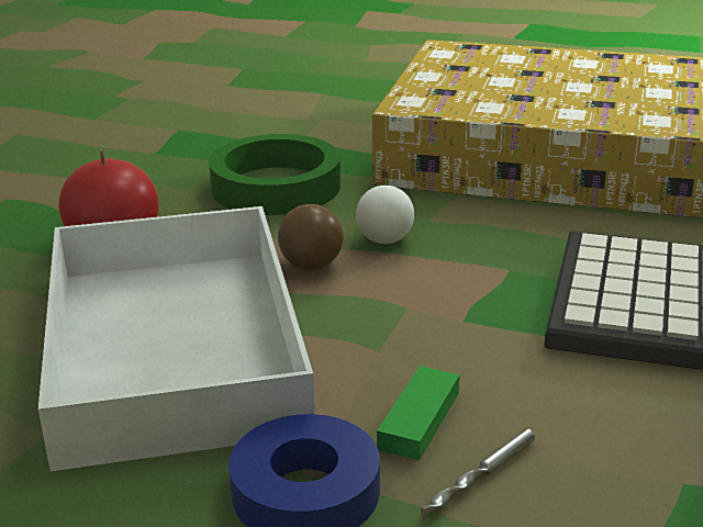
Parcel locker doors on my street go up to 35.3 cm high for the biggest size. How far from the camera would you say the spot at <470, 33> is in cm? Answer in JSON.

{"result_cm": 116.1}

